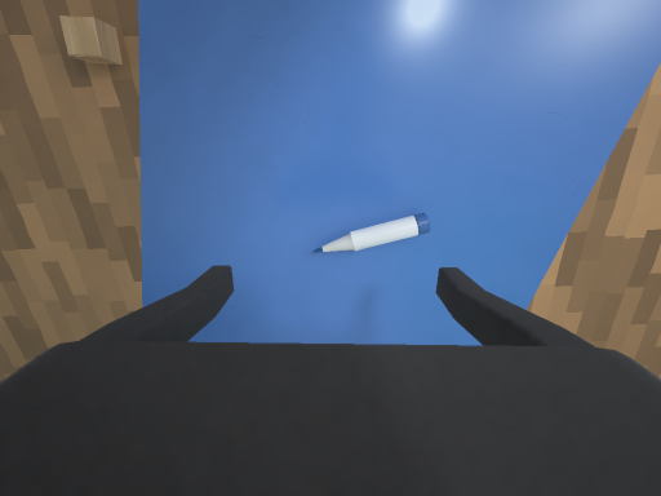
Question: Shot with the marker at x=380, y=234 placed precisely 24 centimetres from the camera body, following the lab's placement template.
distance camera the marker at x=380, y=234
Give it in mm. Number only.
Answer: 240

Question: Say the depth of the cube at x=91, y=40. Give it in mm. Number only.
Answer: 191

